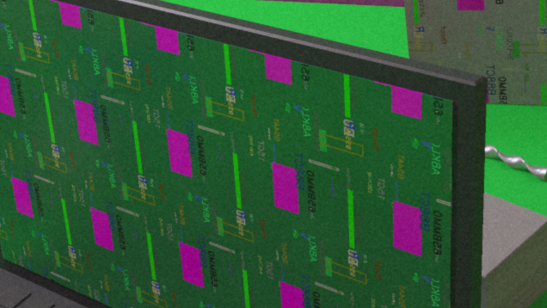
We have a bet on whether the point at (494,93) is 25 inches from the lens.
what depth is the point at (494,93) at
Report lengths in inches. 31.2
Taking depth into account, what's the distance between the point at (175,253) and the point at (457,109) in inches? 7.5
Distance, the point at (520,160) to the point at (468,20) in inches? 3.8
